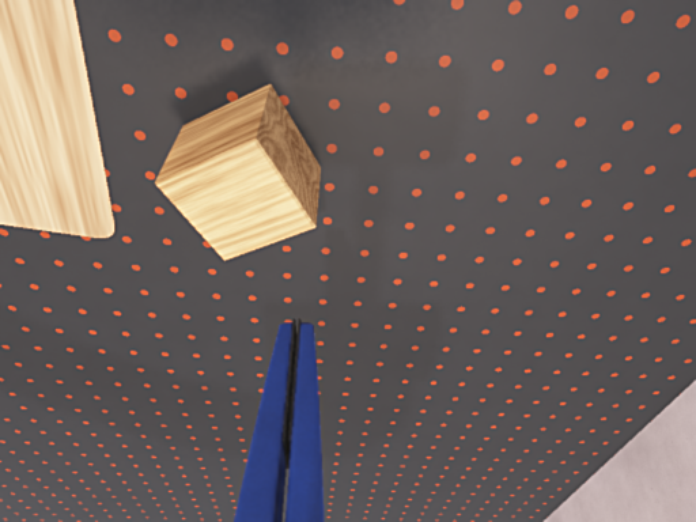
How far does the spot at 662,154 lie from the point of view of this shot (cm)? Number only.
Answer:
22.2
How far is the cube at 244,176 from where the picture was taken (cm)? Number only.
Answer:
17.8
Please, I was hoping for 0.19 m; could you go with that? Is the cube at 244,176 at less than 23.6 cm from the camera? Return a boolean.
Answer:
true
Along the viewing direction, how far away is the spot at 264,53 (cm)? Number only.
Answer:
19.1
